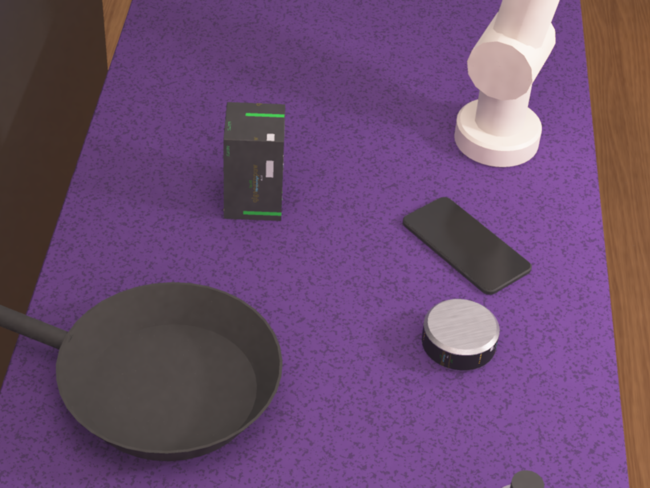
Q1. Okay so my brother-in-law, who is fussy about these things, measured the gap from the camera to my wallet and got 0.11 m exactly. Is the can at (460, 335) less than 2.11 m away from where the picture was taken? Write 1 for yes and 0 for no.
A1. 1

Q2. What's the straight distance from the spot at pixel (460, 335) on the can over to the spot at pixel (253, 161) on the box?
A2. 0.32 m

